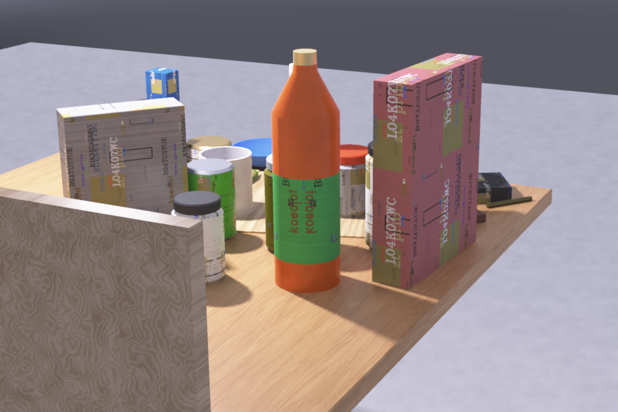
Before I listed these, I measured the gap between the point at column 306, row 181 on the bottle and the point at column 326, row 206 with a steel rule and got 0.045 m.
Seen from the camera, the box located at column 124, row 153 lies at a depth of 1.573 m.
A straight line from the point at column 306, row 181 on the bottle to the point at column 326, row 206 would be 0.045 m long.
